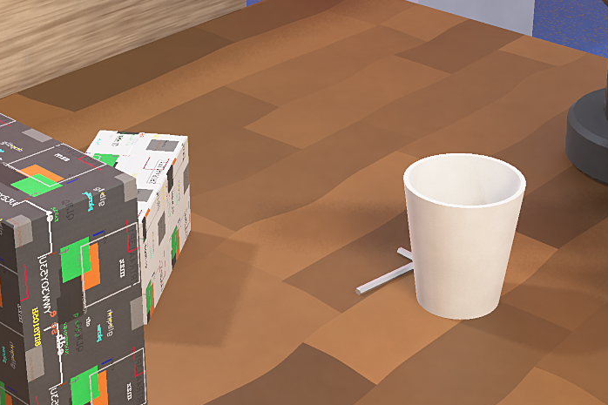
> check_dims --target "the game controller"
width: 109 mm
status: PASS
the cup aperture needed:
63 mm
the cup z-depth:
878 mm
